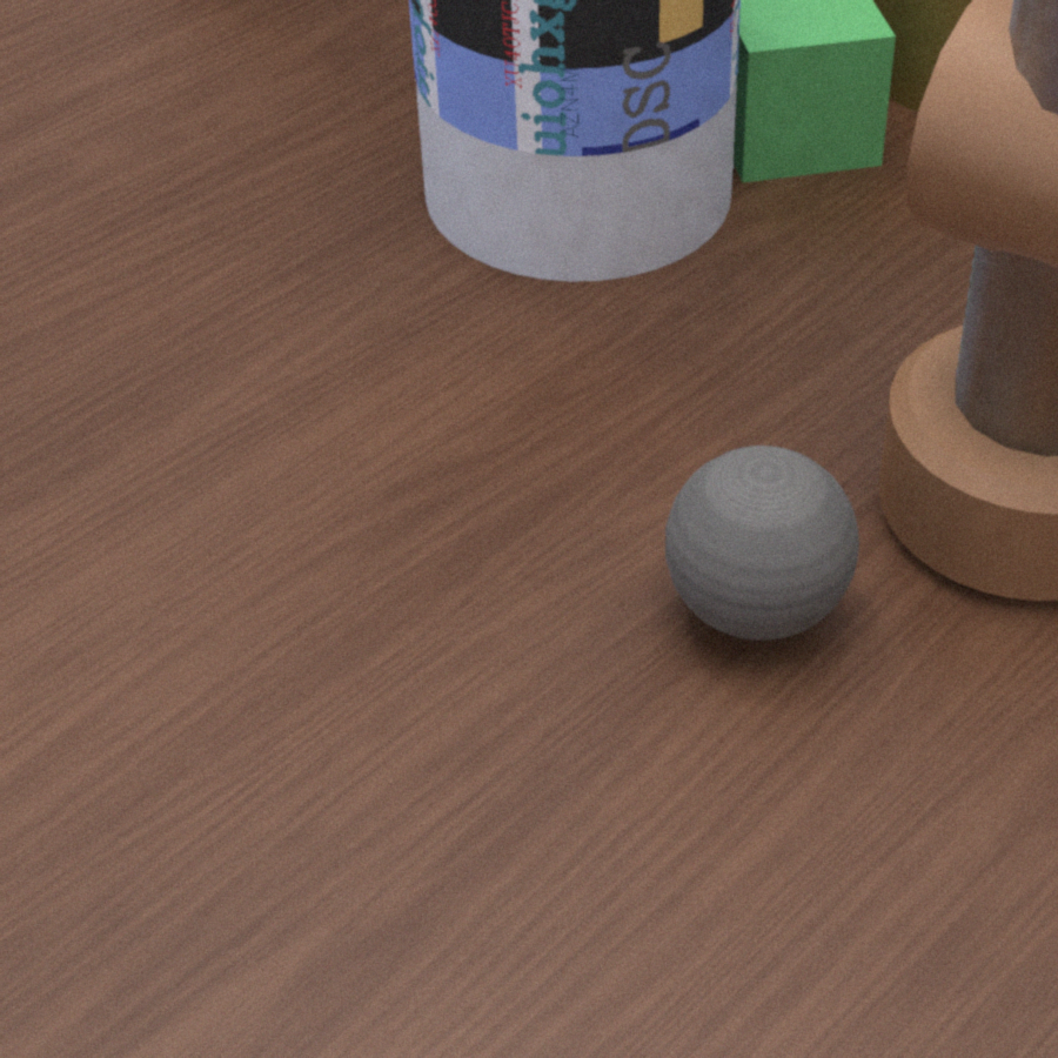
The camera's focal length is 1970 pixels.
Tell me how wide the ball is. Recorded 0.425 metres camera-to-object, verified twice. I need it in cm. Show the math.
Distance ≈ 42.5 cm, as given
Opposite edges: (665, 543), (858, 543)
Apparent size = 858 - 665 = 193 px
Physical size = distance · apparent size / focal length = 42.5 · 193 / 1970 = 4.2 cm
